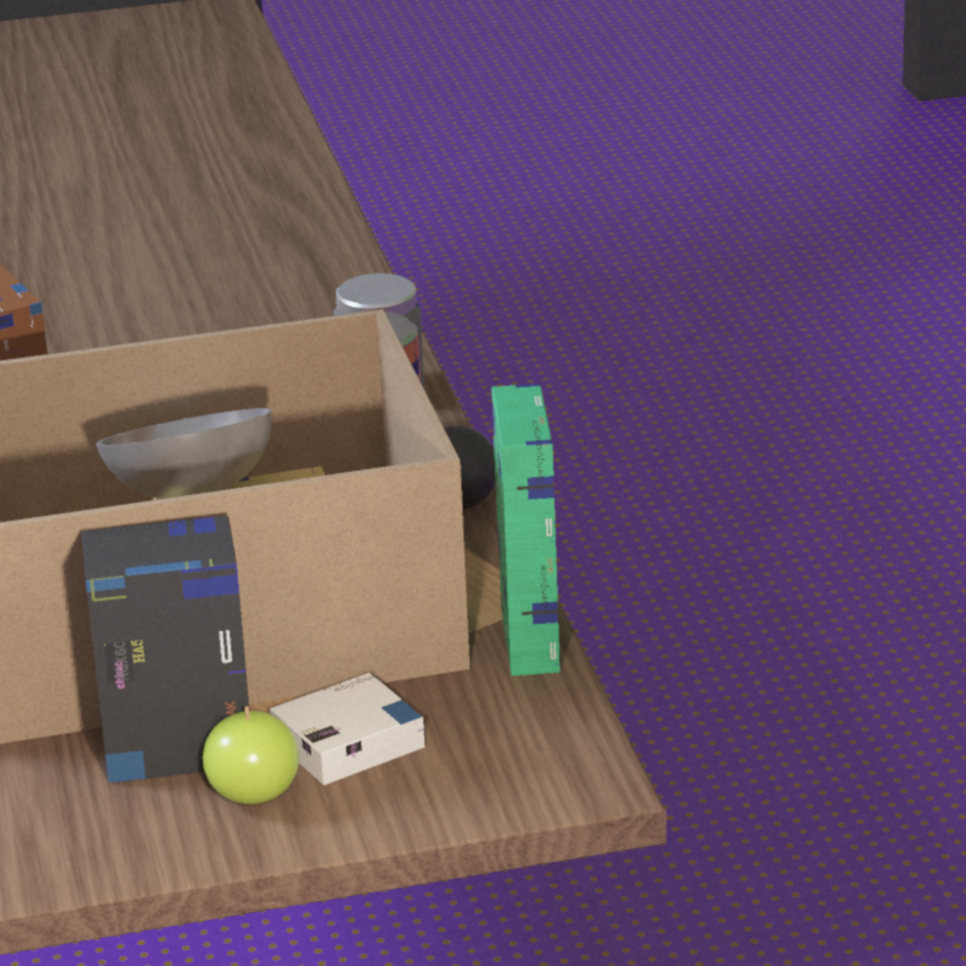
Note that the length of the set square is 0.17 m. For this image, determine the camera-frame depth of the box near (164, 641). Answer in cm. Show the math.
Physical span ≈ 17.4 cm
Edge pixels: (156, 524), (183, 774)
Apparent span = sqrt((183 - 156)^2 + (774 - 524)^2) = 251 px
Focal length ≈ 3180 px
Distance from the camera = focal length * physical span / apparent span = 3180 * 17.4 / 251 = 220.4 cm
